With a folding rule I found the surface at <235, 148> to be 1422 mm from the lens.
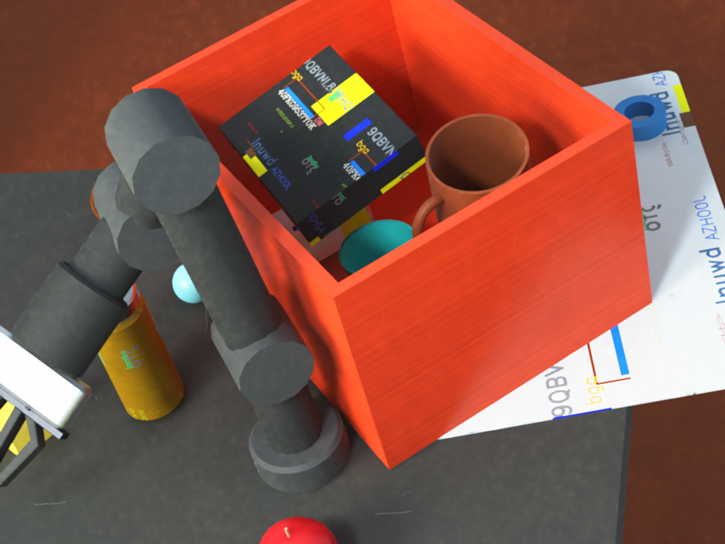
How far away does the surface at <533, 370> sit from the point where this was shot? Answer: 1332 mm
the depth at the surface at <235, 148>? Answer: 1422 mm
